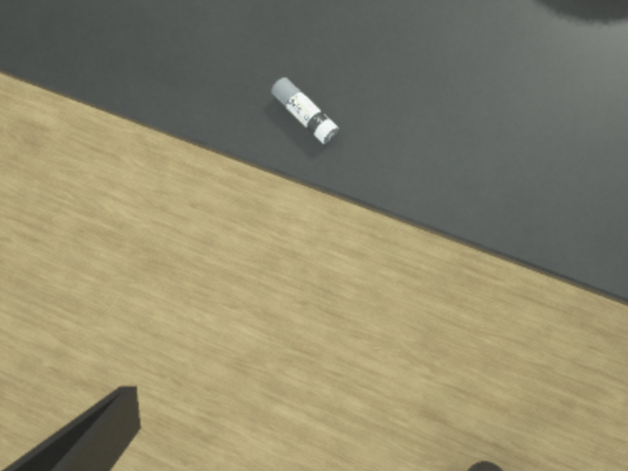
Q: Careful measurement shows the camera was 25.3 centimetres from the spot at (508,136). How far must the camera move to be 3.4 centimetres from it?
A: 21.9 centimetres.
